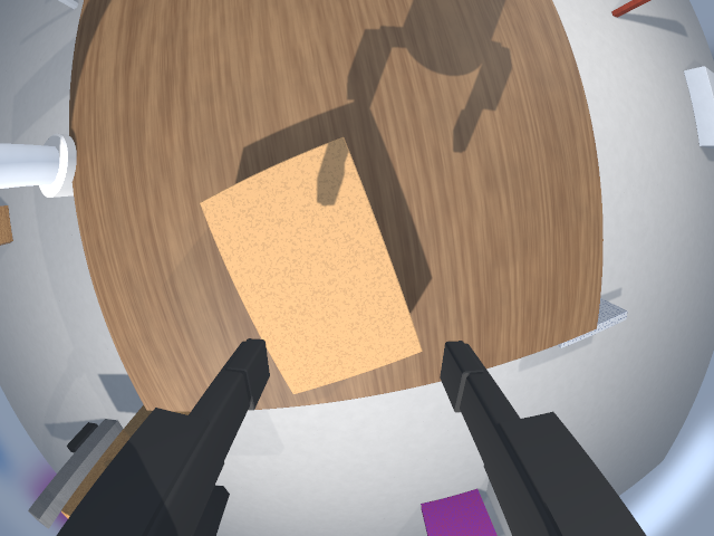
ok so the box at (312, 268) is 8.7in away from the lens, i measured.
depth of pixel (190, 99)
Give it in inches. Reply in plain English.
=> 9.7in.
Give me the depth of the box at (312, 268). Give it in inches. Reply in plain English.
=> It's 8.7in away.
